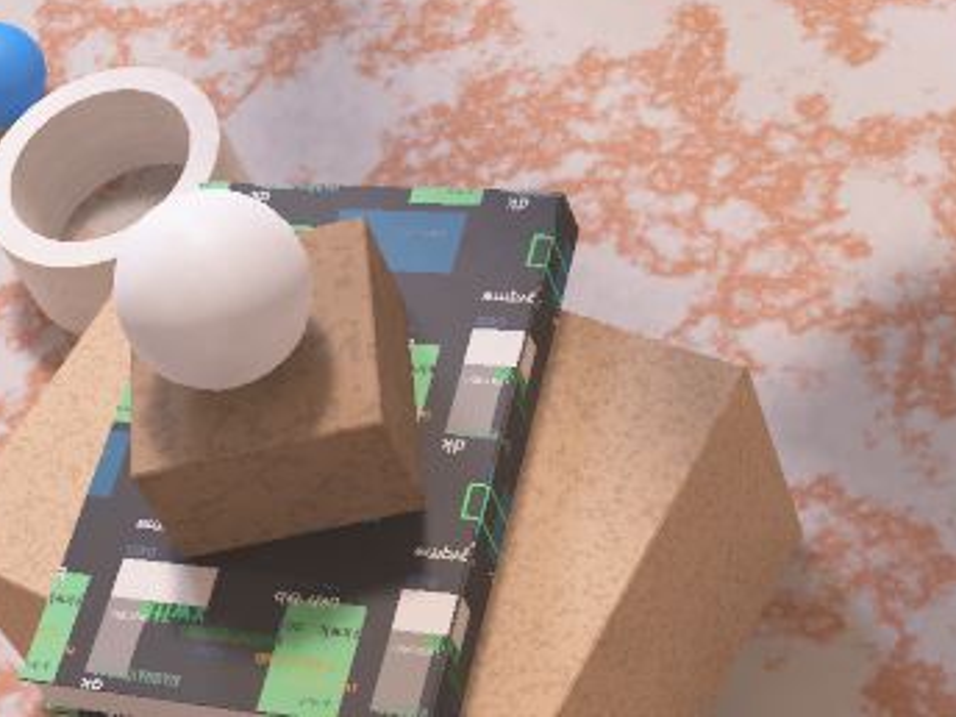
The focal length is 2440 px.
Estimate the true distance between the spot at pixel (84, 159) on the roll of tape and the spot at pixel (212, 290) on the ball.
Approximately 335 millimeters.

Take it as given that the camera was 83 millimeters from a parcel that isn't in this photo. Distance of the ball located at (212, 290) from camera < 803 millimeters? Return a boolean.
true

